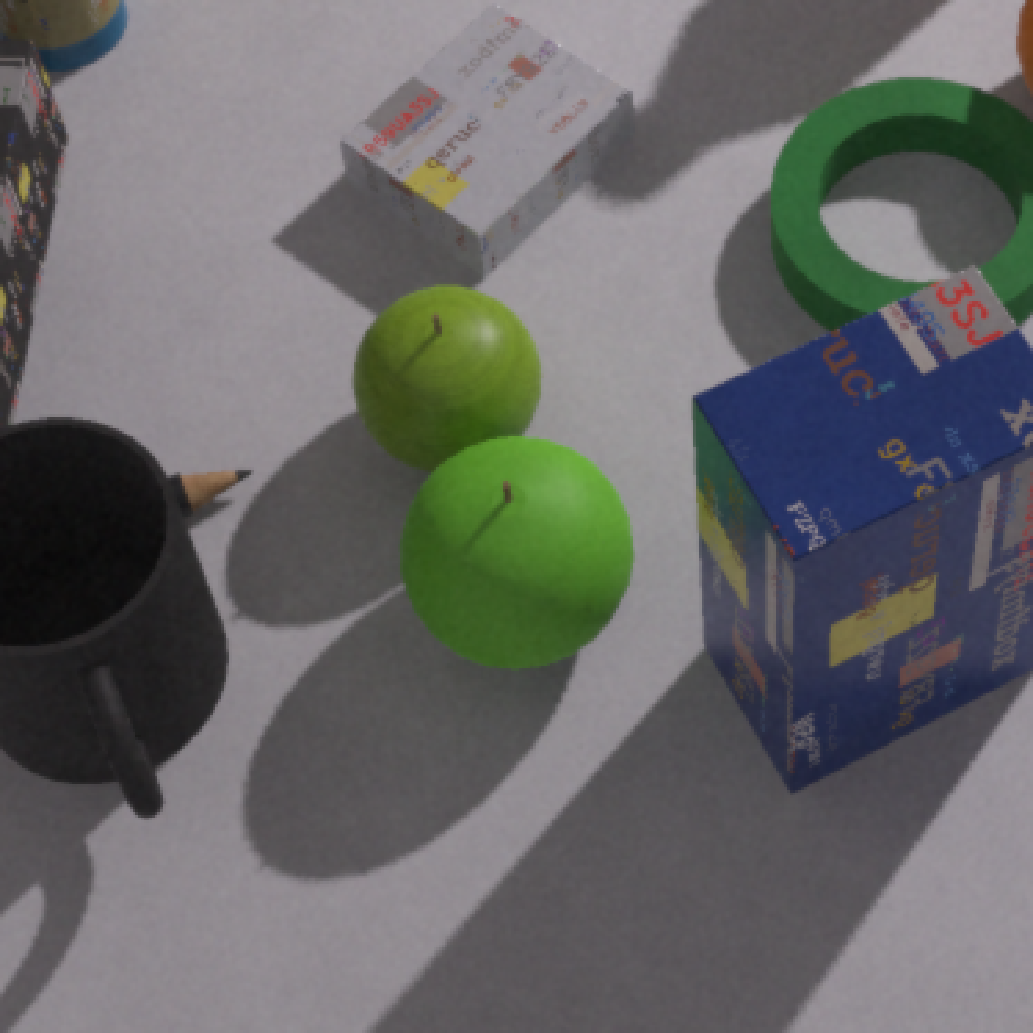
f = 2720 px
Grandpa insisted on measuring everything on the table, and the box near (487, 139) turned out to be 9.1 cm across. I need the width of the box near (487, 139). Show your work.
Actual size ~ 9.1 cm, as given
No estimate is needed, so the answer is 9.1 cm.
